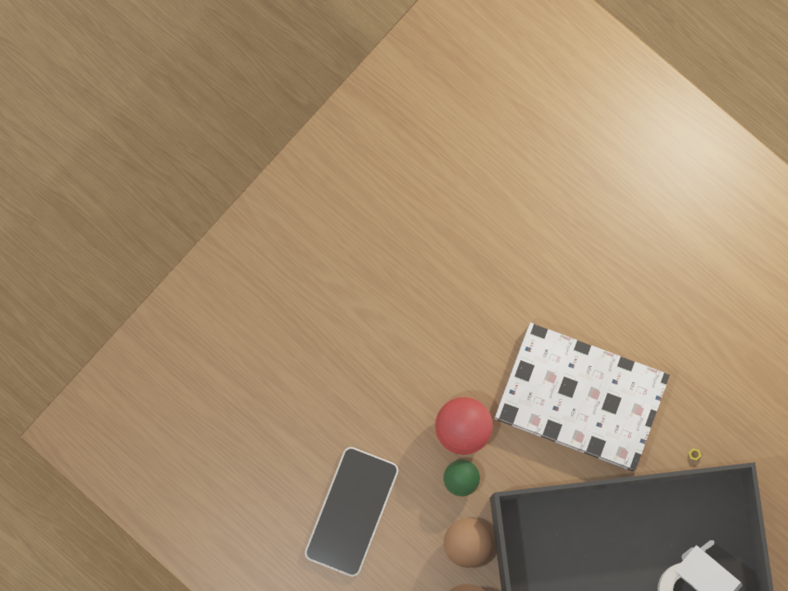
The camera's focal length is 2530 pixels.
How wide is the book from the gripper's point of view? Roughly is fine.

About 12 centimetres.

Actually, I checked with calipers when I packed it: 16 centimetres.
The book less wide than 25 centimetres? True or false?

True.

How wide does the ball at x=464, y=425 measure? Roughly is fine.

9 centimetres wide.

